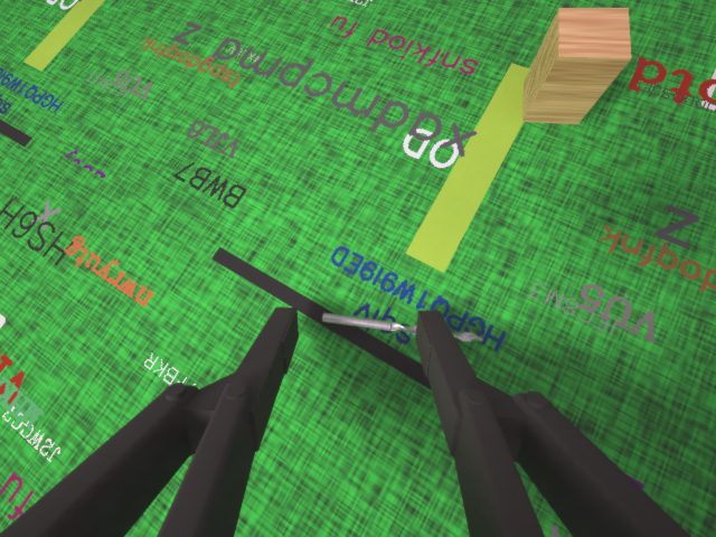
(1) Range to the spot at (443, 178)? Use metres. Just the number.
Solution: 0.15
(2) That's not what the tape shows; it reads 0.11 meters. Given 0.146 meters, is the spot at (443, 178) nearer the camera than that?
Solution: yes
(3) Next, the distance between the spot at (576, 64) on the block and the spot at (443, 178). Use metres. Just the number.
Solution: 0.047
